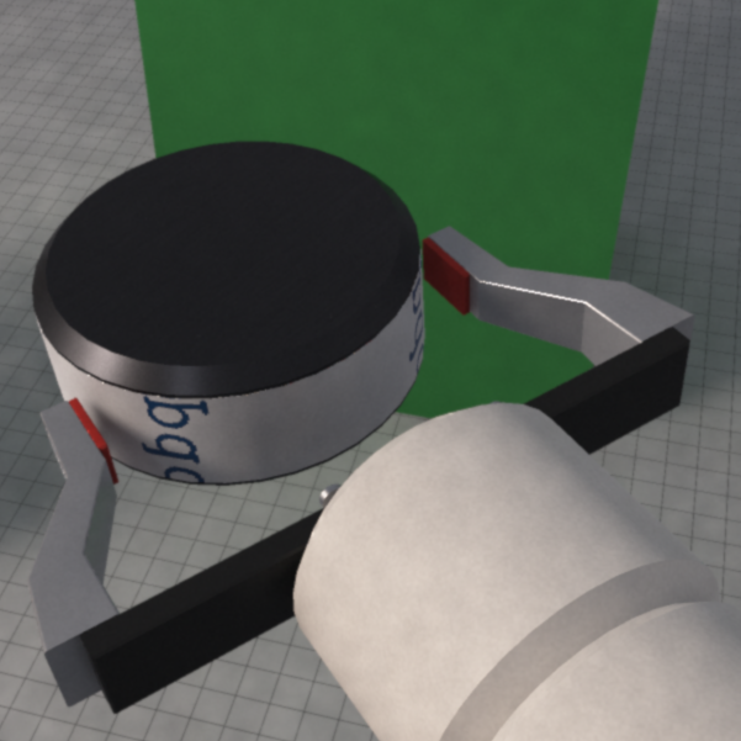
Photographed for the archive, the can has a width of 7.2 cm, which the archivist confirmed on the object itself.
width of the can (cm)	7.2
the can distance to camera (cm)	22.6
